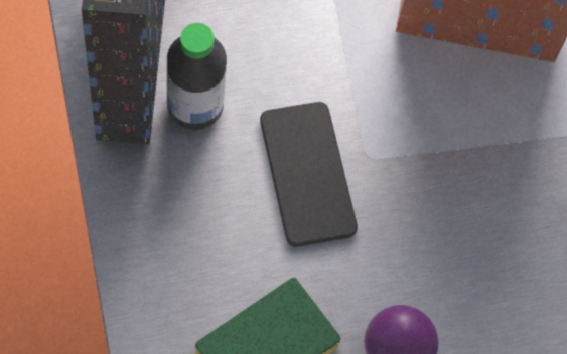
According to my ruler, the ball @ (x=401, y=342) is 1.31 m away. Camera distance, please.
1.31 m from the camera.
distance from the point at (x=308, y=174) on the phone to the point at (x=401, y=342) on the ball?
I get 0.19 m.
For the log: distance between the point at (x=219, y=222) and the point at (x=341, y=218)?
It comes to 0.11 m.
